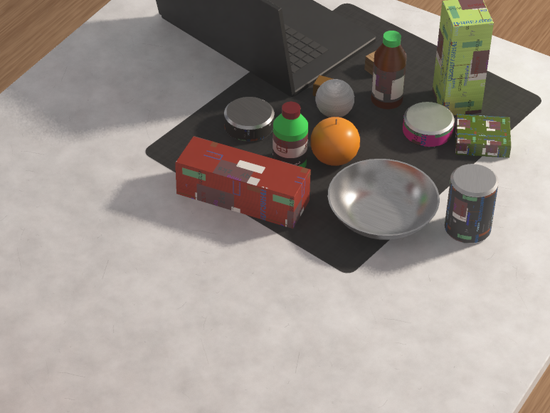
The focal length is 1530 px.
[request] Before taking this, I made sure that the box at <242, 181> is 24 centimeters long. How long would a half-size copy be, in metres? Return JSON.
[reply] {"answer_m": 0.12}
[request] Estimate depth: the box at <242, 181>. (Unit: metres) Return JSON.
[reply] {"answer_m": 2.61}
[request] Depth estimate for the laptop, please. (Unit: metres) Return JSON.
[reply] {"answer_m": 2.8}
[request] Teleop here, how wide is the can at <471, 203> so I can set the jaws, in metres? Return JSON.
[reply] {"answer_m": 0.08}
